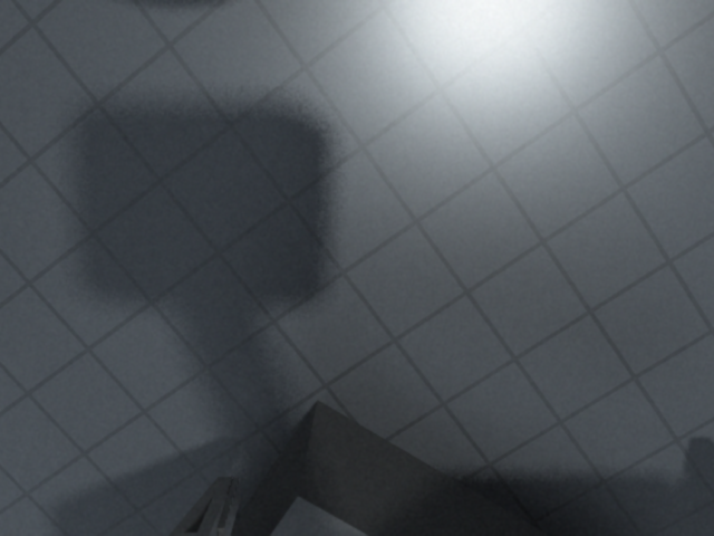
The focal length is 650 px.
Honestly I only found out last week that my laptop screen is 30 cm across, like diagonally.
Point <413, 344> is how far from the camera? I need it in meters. 0.157
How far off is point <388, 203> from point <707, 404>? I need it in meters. 0.093
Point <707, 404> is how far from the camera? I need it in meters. 0.159
